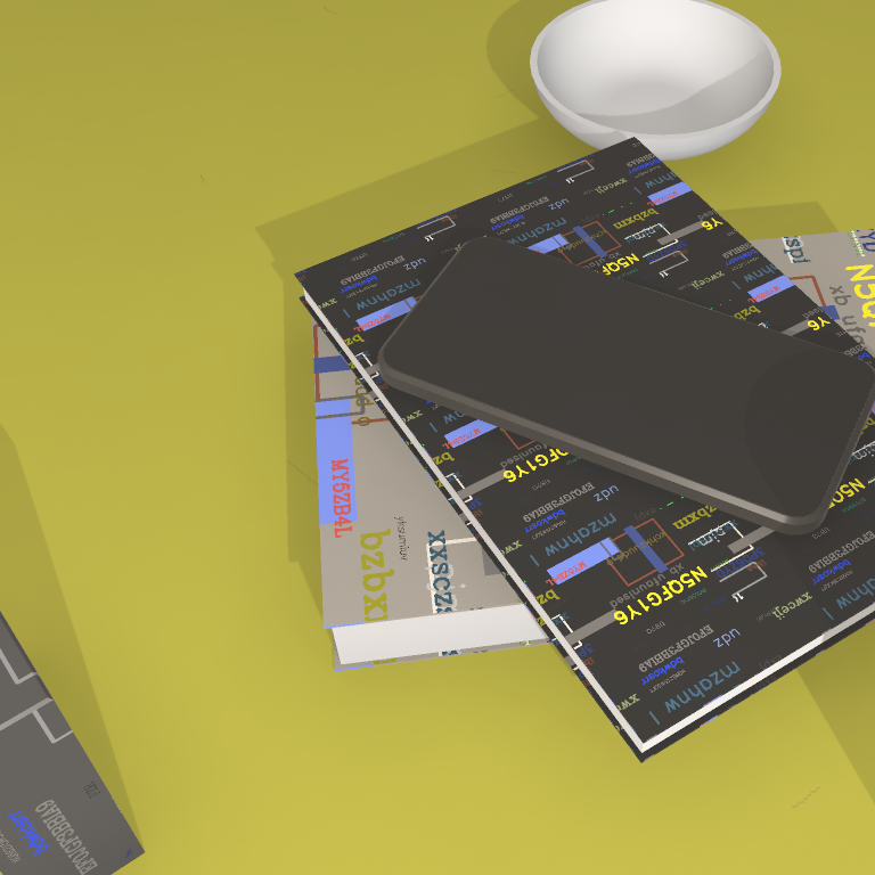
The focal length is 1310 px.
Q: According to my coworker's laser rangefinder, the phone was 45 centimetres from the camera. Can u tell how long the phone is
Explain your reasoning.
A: Depth ≈ 45.0 cm (your figure)
Edges: (421, 296), (850, 457)
Apparent size = √((850 − 421)² + (457 − 296)²) = 458 px
Actual size = depth × apparent size / focal length = 45.0 × 458 / 1310 = 15.7 cm
